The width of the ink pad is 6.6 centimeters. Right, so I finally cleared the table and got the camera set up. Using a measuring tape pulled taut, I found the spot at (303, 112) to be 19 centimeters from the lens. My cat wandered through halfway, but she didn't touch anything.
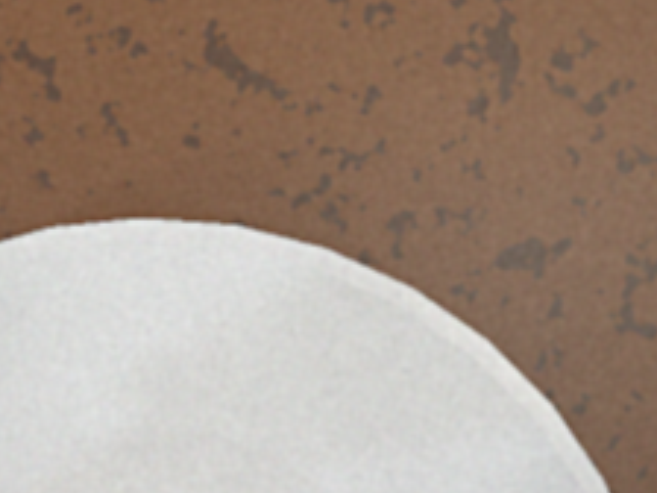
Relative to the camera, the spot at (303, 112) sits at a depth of 19 centimeters.
